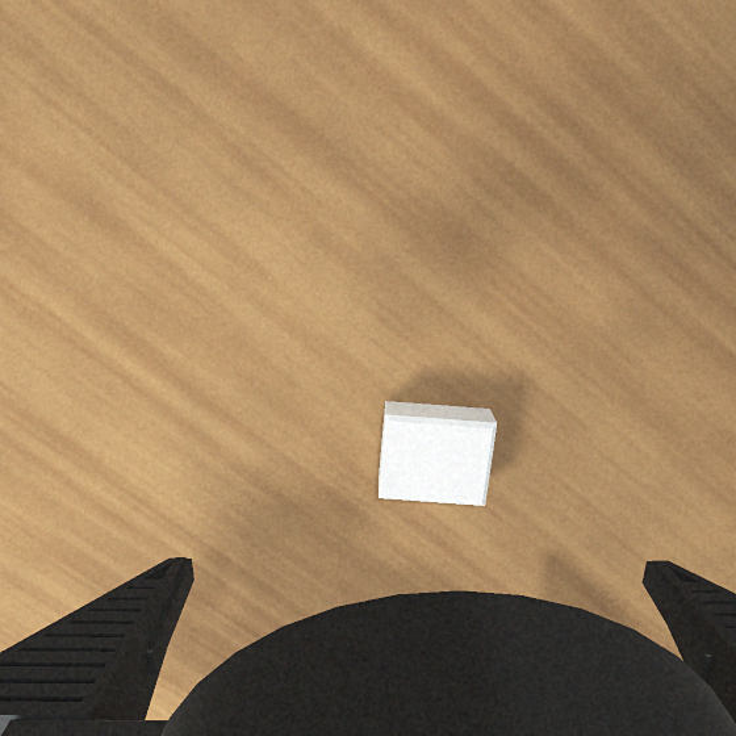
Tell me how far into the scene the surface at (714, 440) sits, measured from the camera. approximately 19.2 cm
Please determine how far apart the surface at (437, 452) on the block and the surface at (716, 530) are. approximately 10.3 cm
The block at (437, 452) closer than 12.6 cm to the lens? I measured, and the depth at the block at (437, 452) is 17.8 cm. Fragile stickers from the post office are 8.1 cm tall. no
